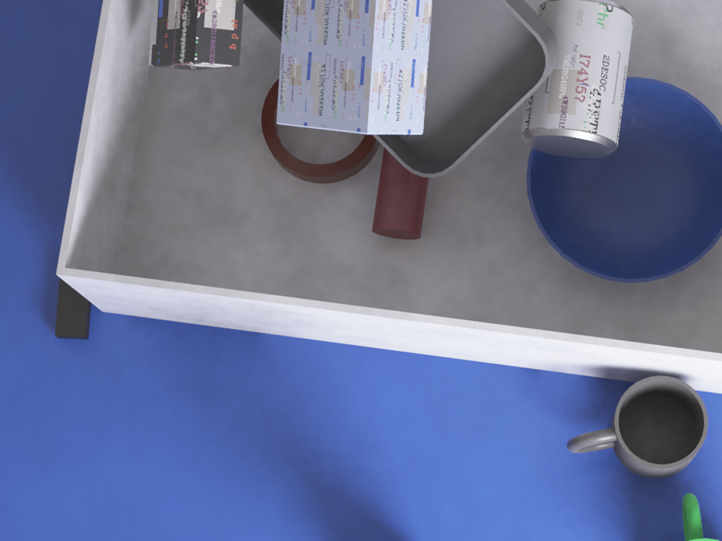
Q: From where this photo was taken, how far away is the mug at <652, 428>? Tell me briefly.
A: Its depth is about 169 centimeters.
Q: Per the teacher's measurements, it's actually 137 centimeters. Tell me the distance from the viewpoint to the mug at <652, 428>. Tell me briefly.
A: It's 137 centimeters, as stated.
